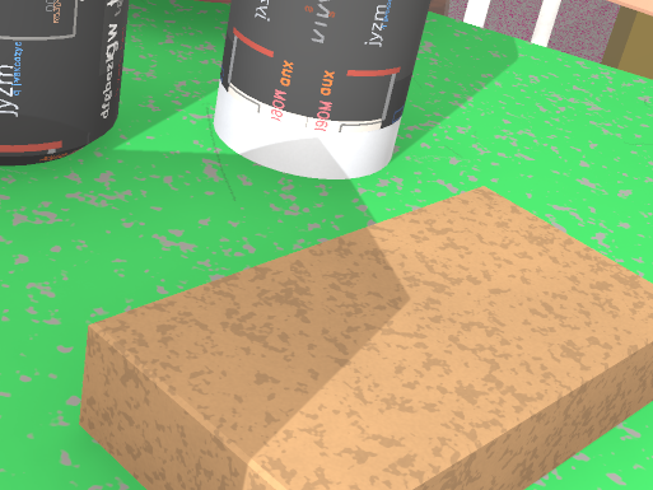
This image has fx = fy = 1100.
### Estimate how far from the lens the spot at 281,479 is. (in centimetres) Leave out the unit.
17.1

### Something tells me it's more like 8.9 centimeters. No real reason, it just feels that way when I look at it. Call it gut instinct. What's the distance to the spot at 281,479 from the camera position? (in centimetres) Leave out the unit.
17.1

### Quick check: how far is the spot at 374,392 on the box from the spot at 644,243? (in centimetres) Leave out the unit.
15.4

